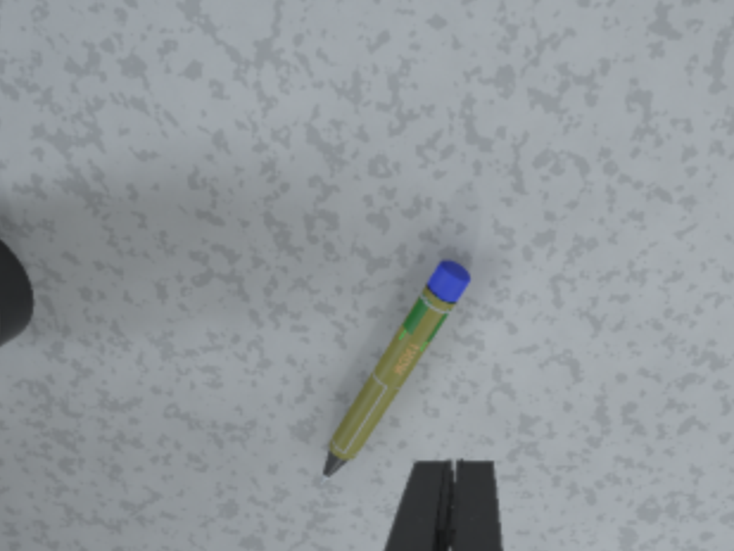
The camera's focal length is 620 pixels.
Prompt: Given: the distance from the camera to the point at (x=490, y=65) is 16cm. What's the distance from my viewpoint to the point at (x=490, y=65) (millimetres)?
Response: 160 mm

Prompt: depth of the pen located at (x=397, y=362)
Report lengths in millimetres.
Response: 183 mm

